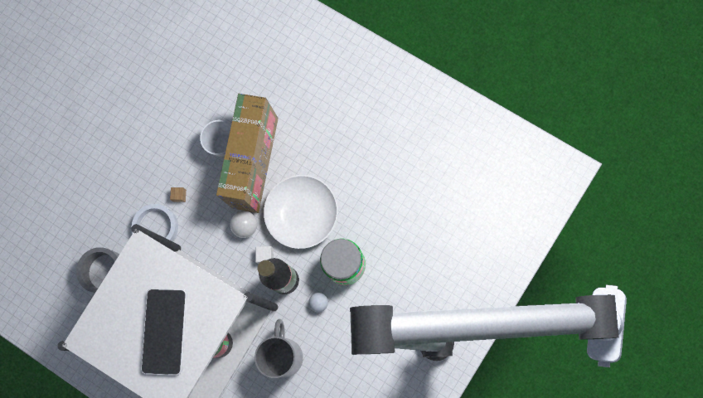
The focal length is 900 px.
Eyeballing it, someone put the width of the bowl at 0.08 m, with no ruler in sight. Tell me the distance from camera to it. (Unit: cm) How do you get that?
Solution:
Physical span ≈ 15.5 cm
Edges: (264, 211), (337, 211)
Span in pixels = 337 - 264 = 73 px
Depth = focal length * physical span / span in pixels = 900 * 15.5 / 73 = 191.1 cm
